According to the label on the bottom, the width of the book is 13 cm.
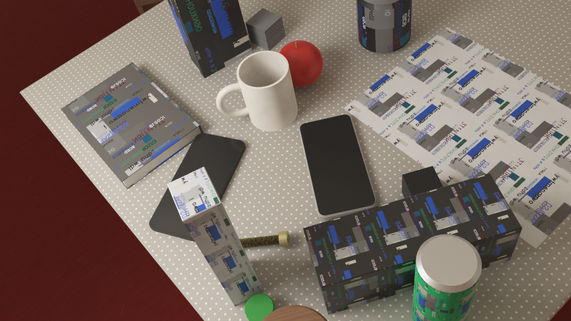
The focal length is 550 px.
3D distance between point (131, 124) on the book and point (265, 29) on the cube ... 24 cm
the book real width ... 13 cm
